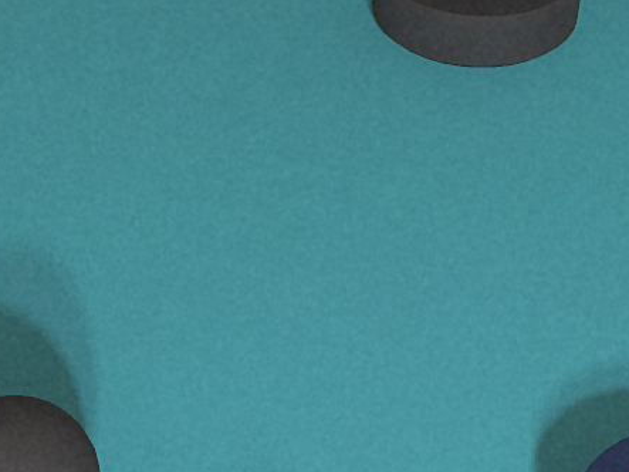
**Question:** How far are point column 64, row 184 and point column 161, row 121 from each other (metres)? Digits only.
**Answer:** 0.071

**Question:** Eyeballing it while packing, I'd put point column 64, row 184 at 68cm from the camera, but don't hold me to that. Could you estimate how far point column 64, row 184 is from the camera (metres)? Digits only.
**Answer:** 0.668

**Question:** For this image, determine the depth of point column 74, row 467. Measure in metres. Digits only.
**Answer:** 0.468

